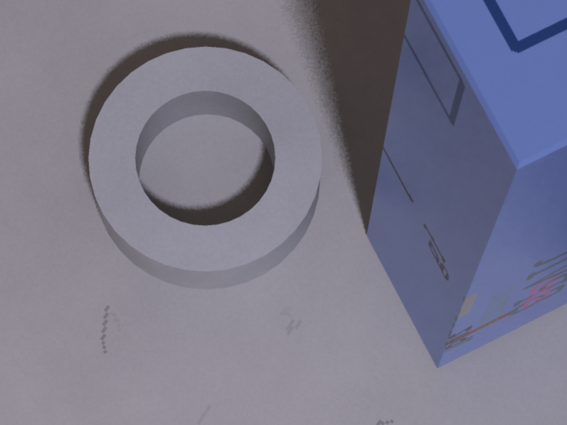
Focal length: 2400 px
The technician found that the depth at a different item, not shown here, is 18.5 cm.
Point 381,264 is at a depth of 56.2 cm.
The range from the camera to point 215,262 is 54.2 cm.
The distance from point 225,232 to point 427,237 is 7 cm.
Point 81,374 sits 55.5 cm from the camera.
